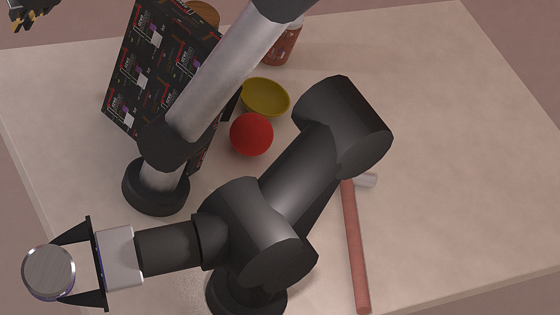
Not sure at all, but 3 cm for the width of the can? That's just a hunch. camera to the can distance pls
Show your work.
Actual size ~ 6.5 cm
Endpoints: (21, 272), (75, 272)
Apparent size = 75 - 21 = 54 px
Focal length ~ 1200 px
Depth = focal length * actual size / apparent size = 1200 * 6.5 / 54 = 144.4 cm
